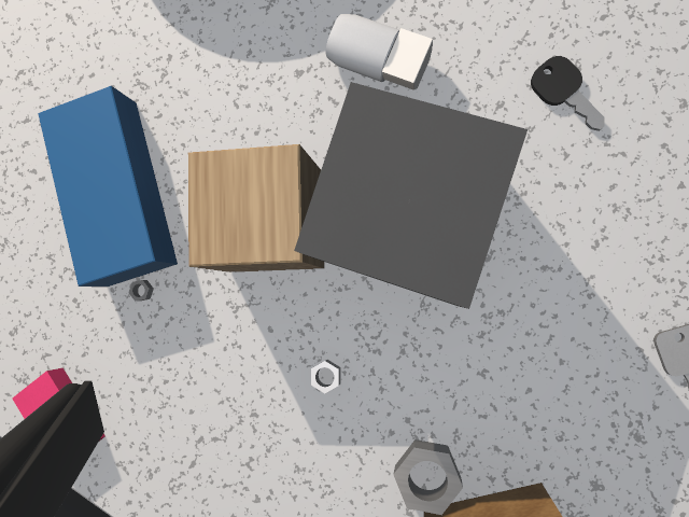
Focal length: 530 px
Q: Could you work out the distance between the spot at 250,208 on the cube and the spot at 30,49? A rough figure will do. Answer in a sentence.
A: In the real scene, the spot at 250,208 on the cube and the spot at 30,49 are separated by 7 inches, point to point.
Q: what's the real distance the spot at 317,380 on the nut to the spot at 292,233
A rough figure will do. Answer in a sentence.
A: The distance from the spot at 317,380 on the nut to the spot at 292,233 is 3 inches.
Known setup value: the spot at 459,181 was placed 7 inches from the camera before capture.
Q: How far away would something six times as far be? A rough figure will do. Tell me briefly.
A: That comes to 42 inches.
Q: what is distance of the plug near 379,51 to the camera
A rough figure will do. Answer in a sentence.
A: The camera sees the plug near 379,51 at a depth of 9 inches.
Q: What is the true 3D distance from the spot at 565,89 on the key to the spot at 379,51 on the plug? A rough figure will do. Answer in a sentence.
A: The Euclidean distance from the spot at 565,89 on the key to the spot at 379,51 on the plug measures 3 inches.
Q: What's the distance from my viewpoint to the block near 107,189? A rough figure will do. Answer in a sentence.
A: The distance between the lens and the block near 107,189 is 10 inches.
